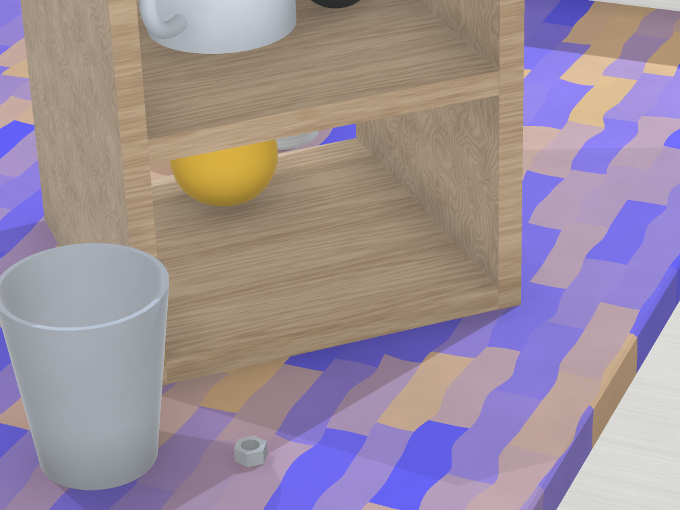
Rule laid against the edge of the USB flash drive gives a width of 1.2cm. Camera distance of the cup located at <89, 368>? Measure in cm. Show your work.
True span: about 7.8 cm
Edge pixels: (13, 366), (163, 366)
Span in the image = 163 - 13 = 150 px
Focal length: about 2110 px
Depth = focal length * true span / span in the image = 2110 * 7.8 / 150 = 109.7 cm
